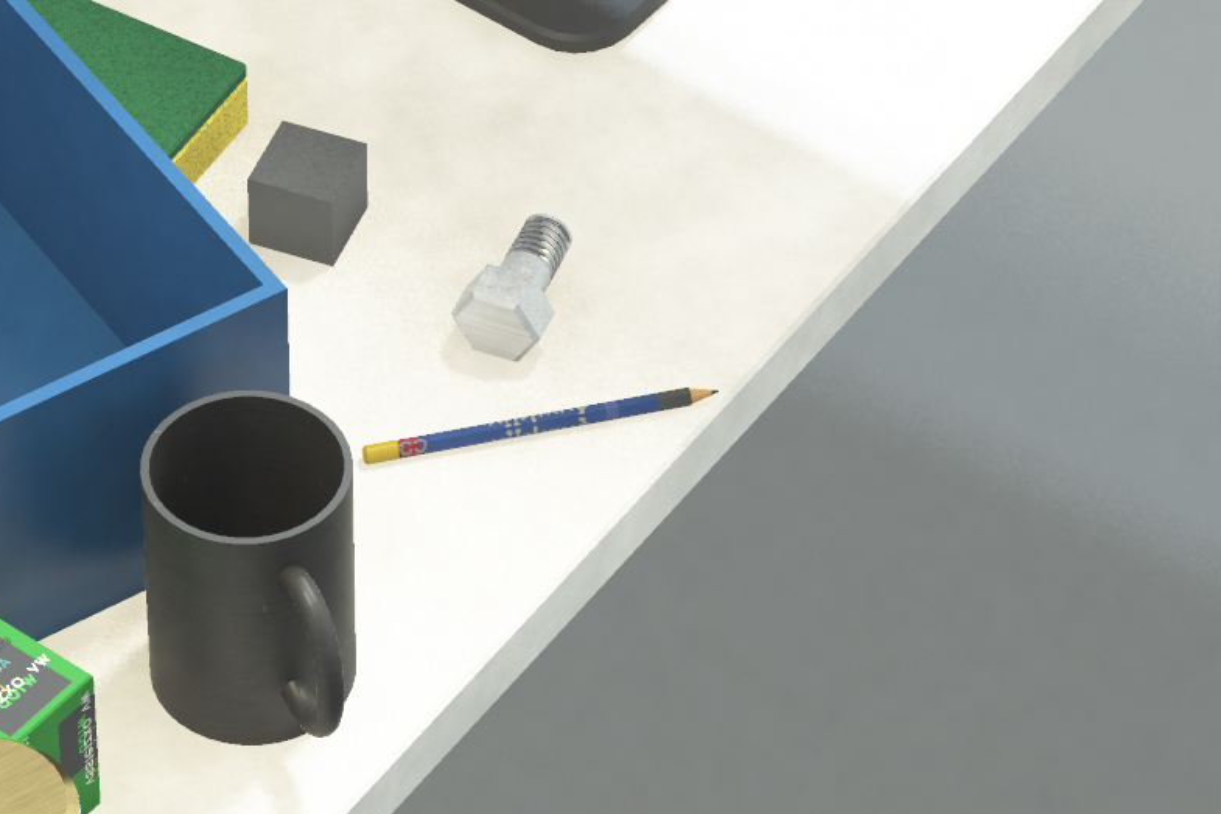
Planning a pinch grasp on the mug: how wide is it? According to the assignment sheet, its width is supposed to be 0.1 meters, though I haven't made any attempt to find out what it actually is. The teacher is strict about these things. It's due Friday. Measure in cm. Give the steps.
Distance from the camera ≈ 255.7 cm
Edges: (146, 570), (354, 565)
Apparent span = √((354 - 146)² + (570 - 565)²) = 208 px
Focal length ≈ 7280 px
Actual span = distance from the camera · apparent span / focal length = 255.7 · 208 / 7280 = 7.3 cm
